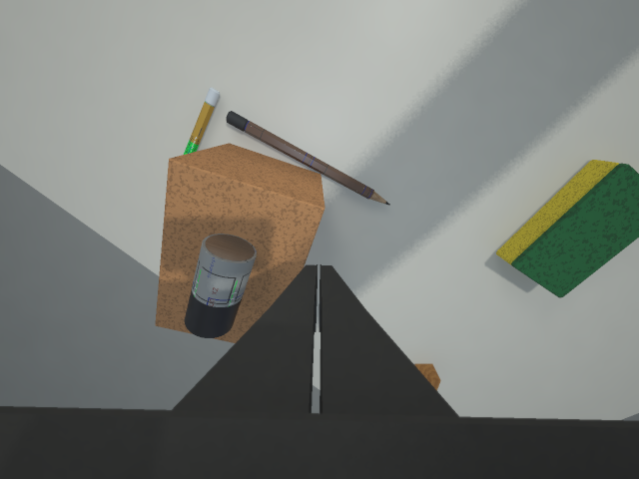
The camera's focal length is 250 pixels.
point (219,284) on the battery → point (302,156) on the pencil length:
4.9in.
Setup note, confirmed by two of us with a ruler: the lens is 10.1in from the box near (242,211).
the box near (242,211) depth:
10.1in.
